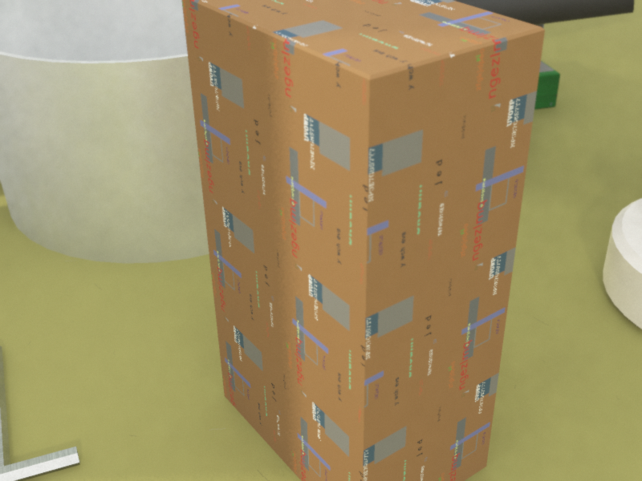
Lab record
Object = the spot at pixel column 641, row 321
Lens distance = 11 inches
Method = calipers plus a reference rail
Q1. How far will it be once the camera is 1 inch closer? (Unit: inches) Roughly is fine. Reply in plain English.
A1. It works out to 10 inches.

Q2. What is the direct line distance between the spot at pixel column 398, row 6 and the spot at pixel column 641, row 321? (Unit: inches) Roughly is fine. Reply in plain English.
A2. It comes to 6 inches.

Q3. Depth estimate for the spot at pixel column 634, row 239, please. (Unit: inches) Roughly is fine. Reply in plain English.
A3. That's 11 inches.

